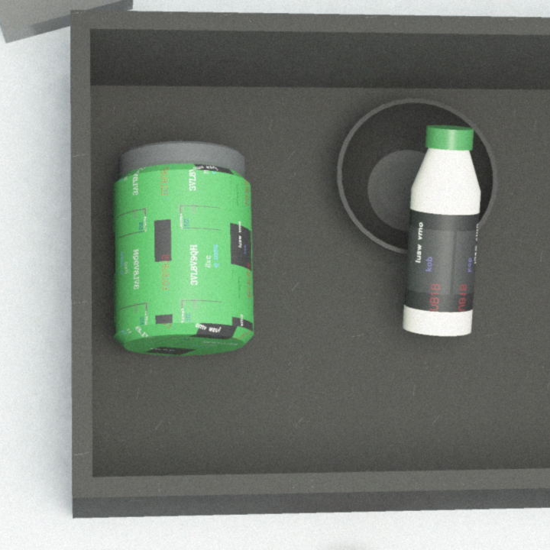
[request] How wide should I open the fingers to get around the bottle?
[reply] Looks like 0.04 m.
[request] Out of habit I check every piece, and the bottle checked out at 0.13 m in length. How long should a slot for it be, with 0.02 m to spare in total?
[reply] That would be 0.15 m.
